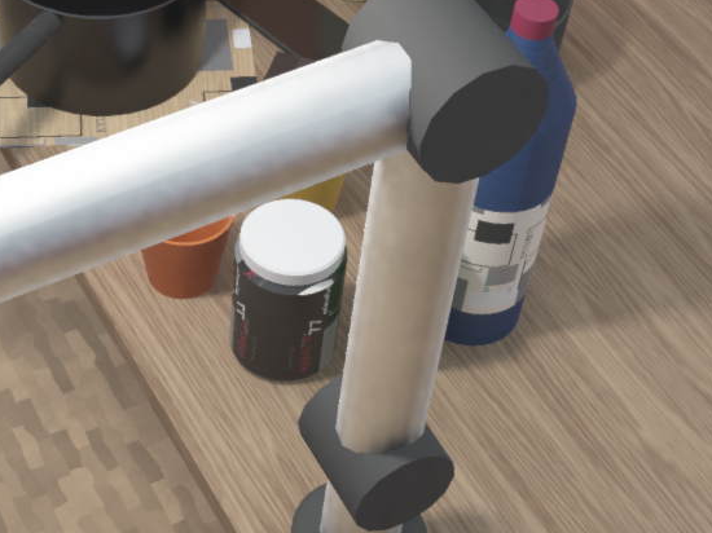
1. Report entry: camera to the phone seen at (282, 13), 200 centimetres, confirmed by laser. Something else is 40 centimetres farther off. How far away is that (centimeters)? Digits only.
240
